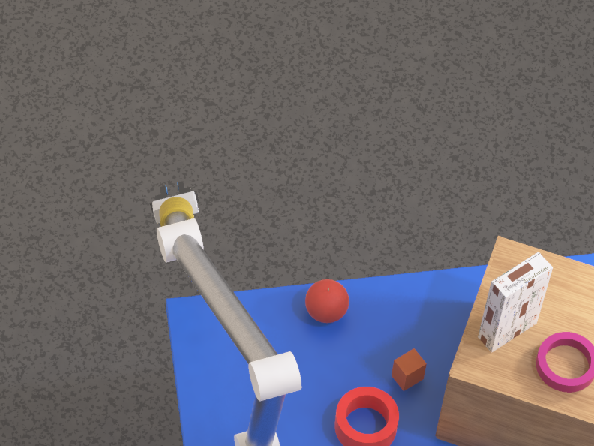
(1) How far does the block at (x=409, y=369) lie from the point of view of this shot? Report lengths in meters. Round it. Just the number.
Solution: 3.4
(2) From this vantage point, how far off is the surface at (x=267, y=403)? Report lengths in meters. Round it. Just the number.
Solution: 3
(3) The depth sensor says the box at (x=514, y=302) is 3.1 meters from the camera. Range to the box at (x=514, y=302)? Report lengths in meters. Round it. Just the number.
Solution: 3.1
